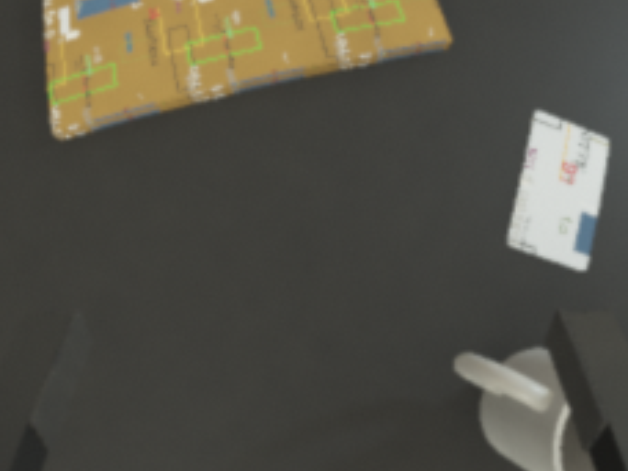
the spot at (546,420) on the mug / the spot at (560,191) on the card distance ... 14.9 centimeters.
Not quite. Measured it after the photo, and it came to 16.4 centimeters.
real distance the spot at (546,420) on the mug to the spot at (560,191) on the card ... 16.4 centimeters.
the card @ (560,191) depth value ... 32.6 centimeters.
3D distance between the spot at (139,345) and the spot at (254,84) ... 17.5 centimeters.
